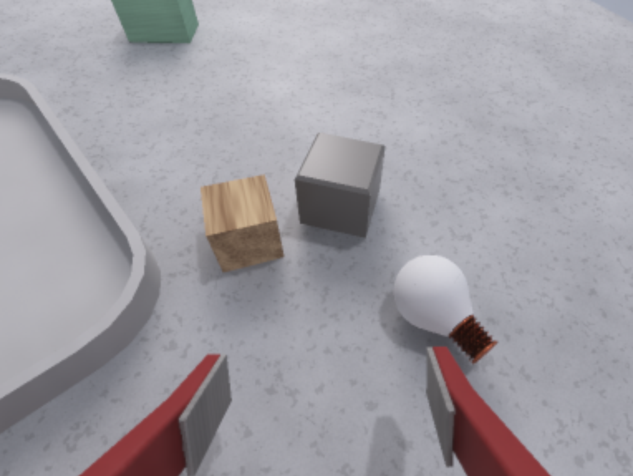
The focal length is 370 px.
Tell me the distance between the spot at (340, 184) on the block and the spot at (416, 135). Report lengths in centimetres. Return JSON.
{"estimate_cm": 9.1}
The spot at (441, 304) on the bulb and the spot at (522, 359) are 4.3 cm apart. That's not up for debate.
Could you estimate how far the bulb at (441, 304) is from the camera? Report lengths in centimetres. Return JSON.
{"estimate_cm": 12}
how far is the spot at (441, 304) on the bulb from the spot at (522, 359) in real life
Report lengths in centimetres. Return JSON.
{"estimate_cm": 4.3}
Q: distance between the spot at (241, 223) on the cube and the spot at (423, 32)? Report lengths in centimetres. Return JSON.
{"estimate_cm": 24.8}
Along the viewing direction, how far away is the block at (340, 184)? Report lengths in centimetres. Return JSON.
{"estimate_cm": 14.4}
